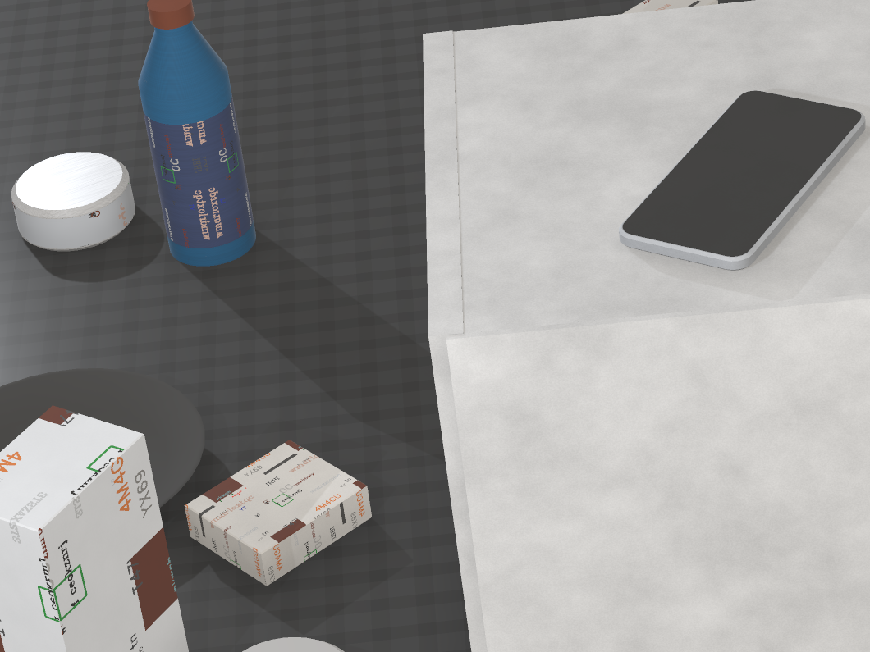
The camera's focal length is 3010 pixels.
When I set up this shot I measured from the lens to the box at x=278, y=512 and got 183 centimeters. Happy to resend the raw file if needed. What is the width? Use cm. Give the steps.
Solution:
Depth = 183.0 cm (as stated)
Edge pixels: (215, 552), (341, 469)
Span in the image = sqrt((341 - 215)^2 + (552 - 469)^2) = 151 px
Physical span = depth * span in the image / focal length = 183.0 * 151 / 3010 = 9.2 cm
